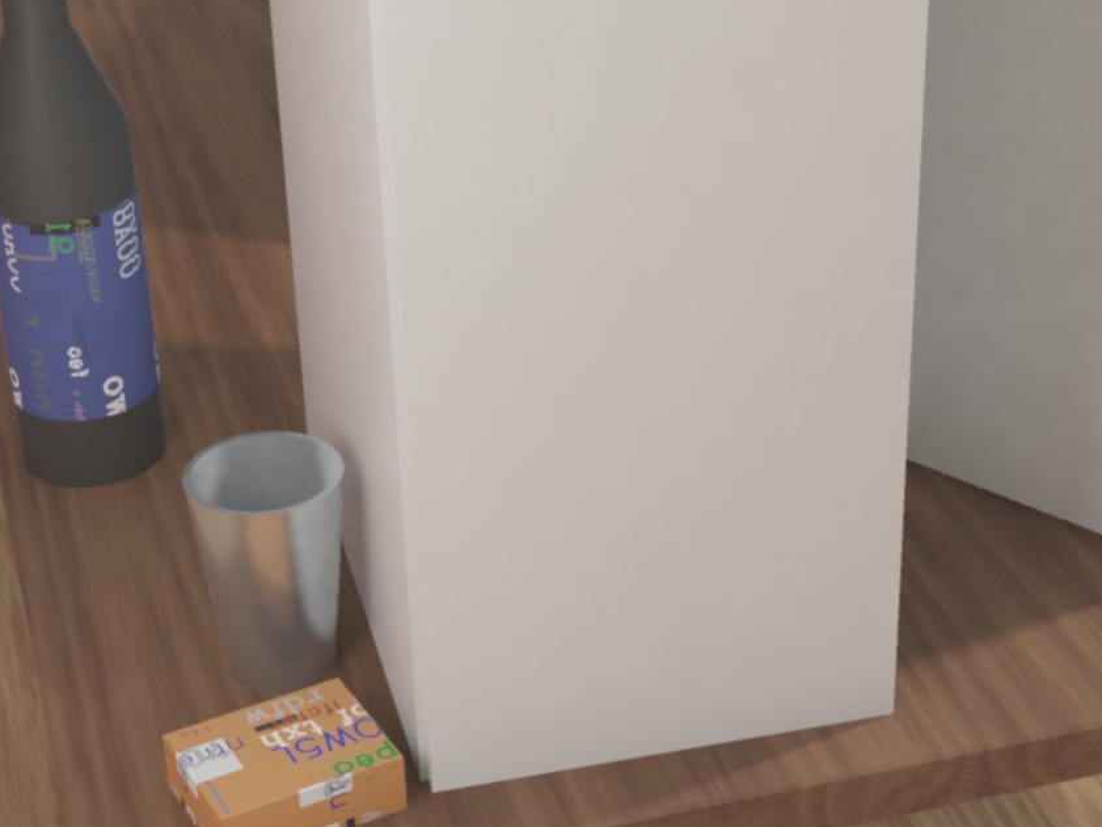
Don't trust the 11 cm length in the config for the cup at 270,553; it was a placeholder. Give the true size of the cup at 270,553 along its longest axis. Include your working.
Depth ≈ 116.8 cm
Endpoints: (262, 431), (262, 691)
Size in the image = 691 - 431 = 260 px
Focal length ≈ 2590 px
Real size = depth · size in the image / focal length = 116.8 · 260 / 2590 = 11.7 cm
